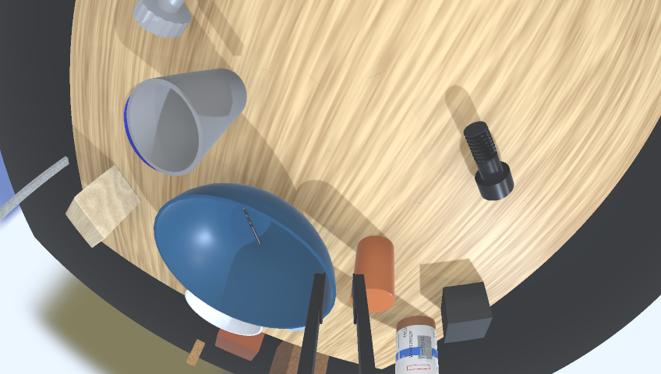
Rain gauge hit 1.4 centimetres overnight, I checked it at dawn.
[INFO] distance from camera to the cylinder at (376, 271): 22.4 centimetres
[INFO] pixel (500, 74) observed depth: 16.3 centimetres
